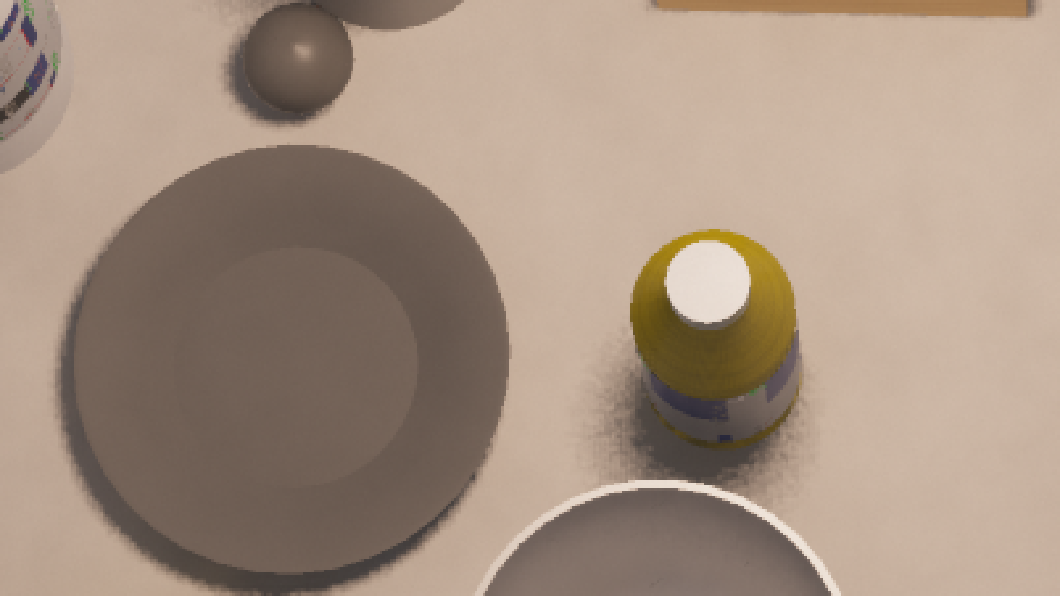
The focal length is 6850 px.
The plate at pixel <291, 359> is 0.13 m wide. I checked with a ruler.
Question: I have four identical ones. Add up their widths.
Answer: 0.52 m

